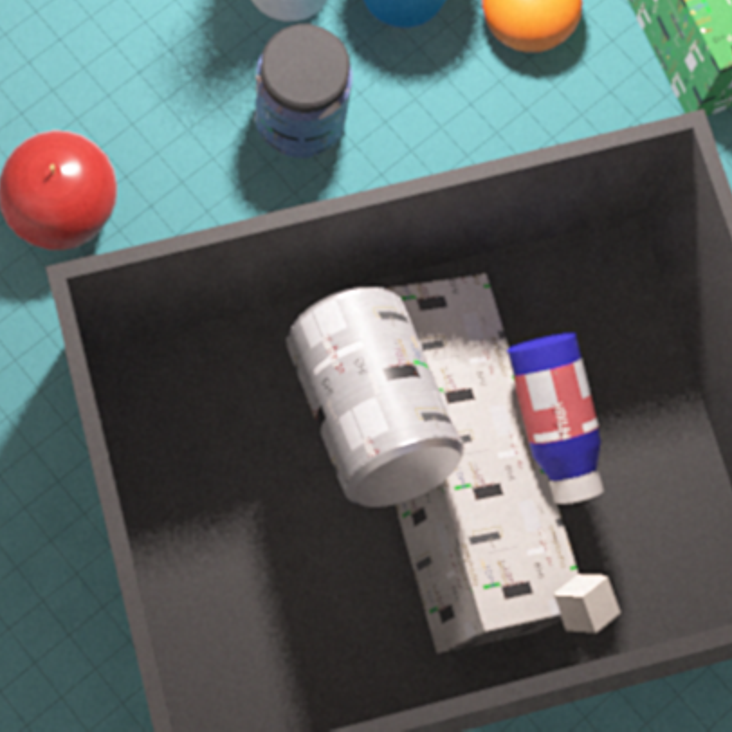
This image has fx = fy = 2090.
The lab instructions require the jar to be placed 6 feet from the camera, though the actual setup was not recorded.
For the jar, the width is 0.2 feet.
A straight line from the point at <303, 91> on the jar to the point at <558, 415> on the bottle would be 0.9 feet long.
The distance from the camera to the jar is 4.3 feet.
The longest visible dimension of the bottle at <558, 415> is 0.3 feet.
